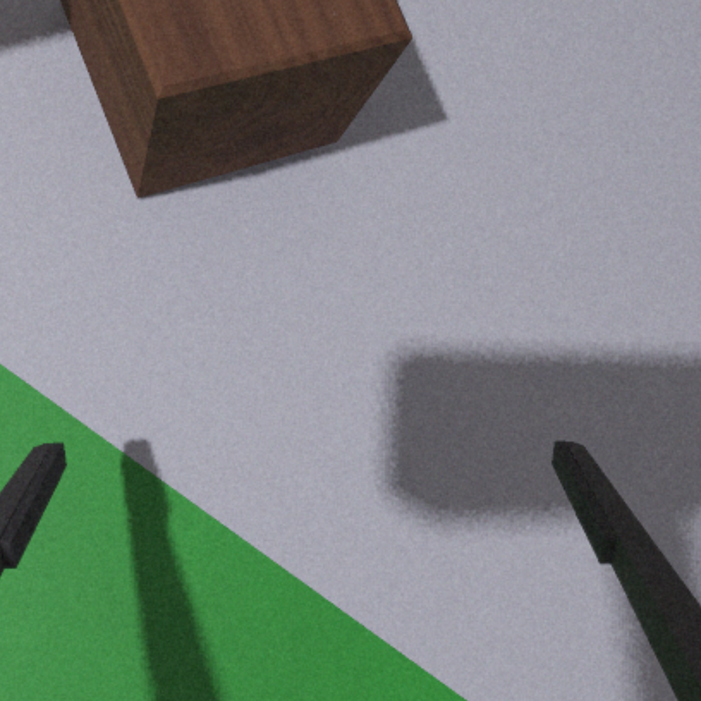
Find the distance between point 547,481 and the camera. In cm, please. Maybe 19 cm.
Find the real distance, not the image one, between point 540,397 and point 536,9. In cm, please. Estimated: 10.5 cm.
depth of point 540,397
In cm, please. It's 19.3 cm away.
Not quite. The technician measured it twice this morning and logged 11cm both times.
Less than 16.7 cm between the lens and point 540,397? yes
